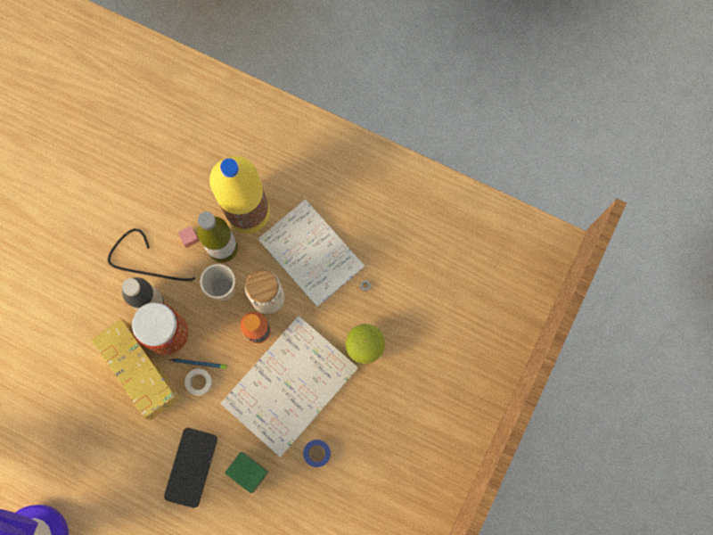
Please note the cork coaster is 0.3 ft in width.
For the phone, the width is 0.2 ft.
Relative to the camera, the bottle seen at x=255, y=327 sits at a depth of 6.1 ft.
